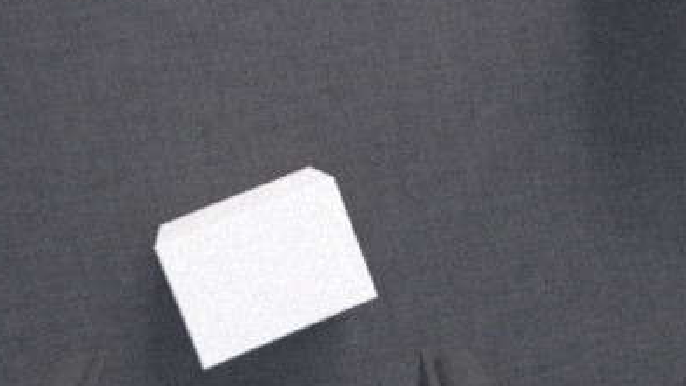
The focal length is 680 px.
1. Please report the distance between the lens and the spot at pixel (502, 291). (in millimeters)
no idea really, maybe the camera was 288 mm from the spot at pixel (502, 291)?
Roughly 277 mm.
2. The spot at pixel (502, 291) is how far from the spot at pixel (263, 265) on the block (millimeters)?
Roughly 111 mm.
